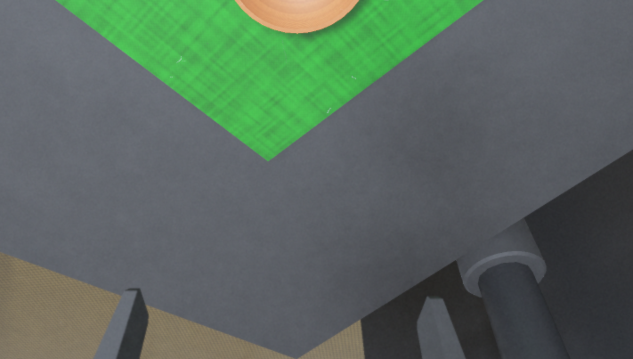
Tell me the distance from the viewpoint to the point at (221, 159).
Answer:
44.6 centimetres.
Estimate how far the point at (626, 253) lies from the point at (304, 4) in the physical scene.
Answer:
48.6 centimetres.
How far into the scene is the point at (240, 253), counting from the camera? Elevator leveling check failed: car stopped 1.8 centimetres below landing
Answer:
54.4 centimetres.
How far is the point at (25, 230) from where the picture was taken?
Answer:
50.6 centimetres.
